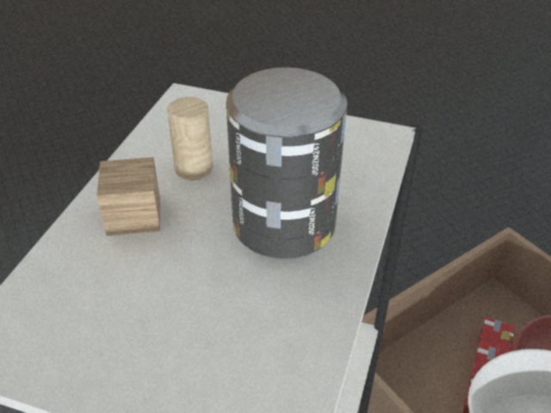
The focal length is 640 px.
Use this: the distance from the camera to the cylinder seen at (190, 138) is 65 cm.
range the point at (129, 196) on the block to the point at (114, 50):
207.9 cm.
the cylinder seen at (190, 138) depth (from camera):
65 cm.
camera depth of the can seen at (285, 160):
51.7 cm.
